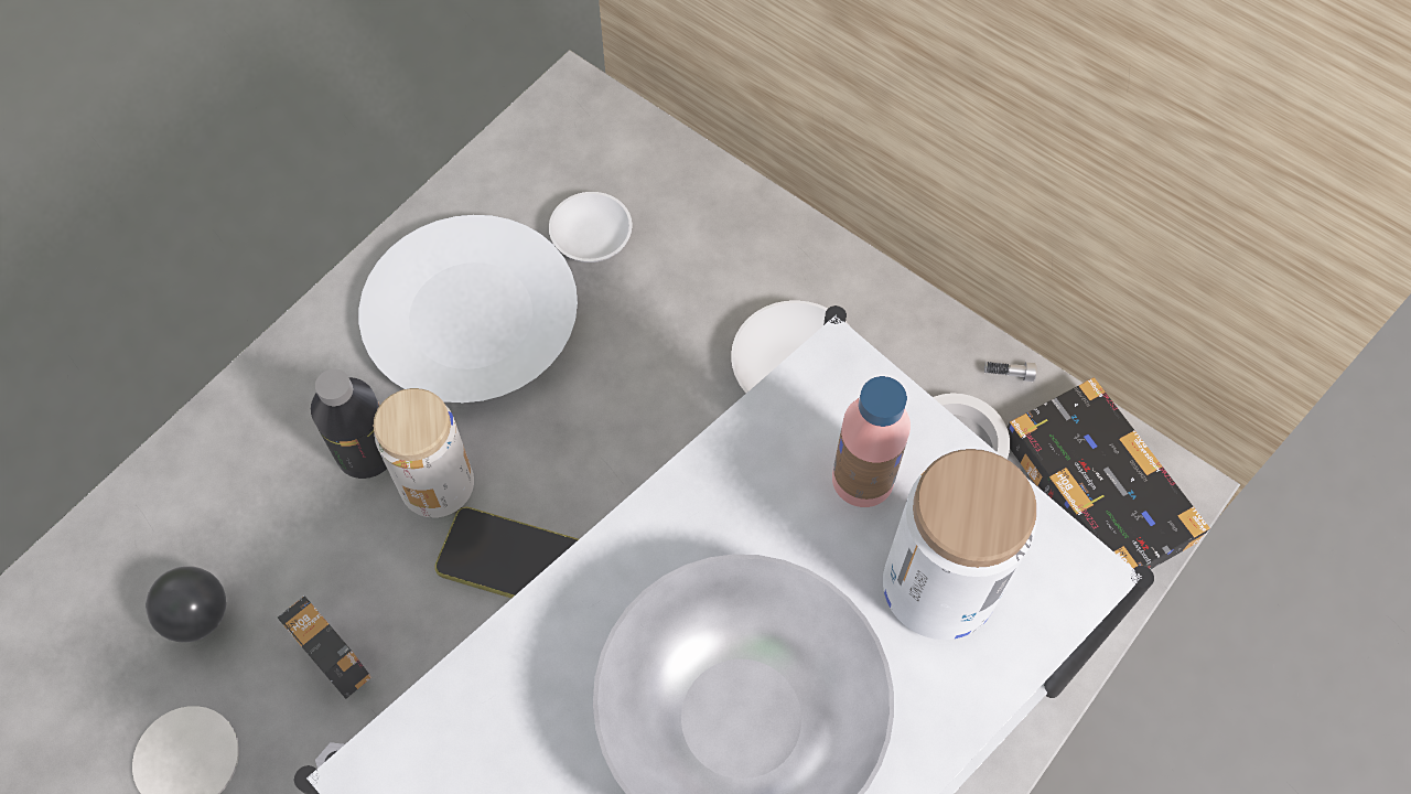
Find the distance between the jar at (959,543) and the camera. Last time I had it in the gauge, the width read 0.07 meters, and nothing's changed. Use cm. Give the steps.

Real size ~ 7.0 cm (given)
Endpoints: (898, 524), (1019, 564)
Apparent size = sqrt((1019 - 898)**2 + (564 - 524)**2) = 127 px
Focal length ~ 1420 px
Depth = focal length * real size / apparent size = 1420 * 7.0 / 127 = 78.3 cm
